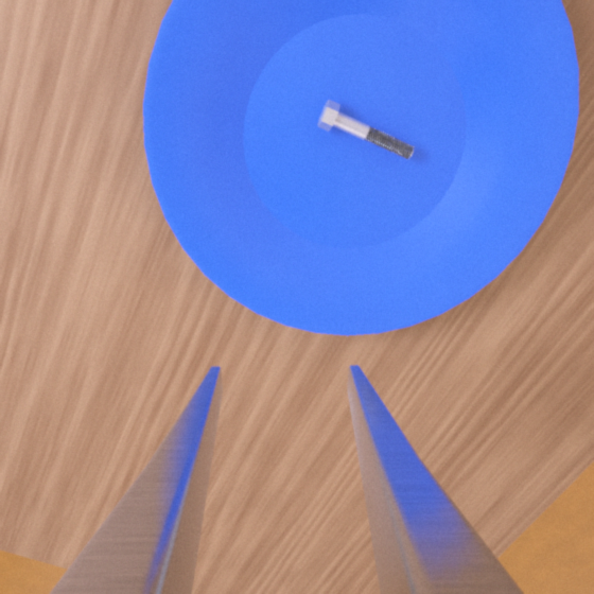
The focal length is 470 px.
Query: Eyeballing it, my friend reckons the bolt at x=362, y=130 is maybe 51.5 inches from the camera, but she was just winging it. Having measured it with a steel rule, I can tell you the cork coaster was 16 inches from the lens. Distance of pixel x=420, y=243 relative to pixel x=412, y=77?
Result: ~2.6 inches
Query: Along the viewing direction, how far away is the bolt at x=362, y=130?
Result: ~7.3 inches
